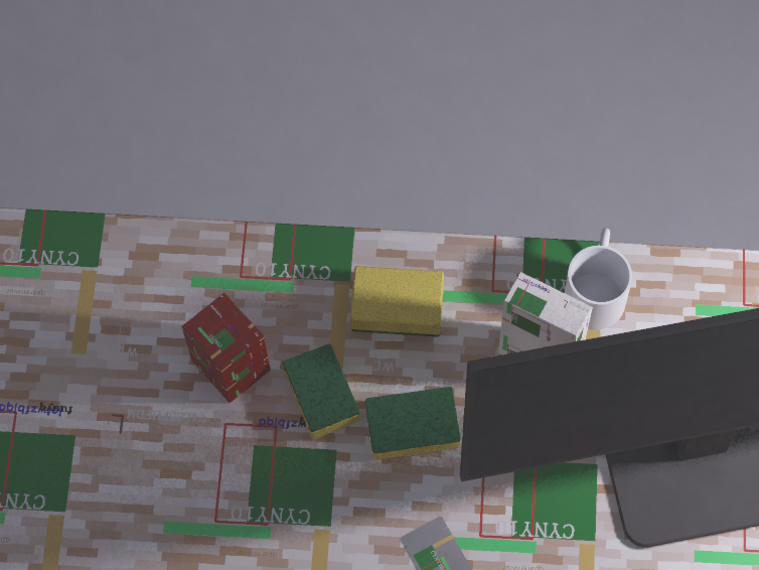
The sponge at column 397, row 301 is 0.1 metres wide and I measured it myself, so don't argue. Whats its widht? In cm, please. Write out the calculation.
Physical size: about 10.0 cm, as given
Answer: 10.0 cm
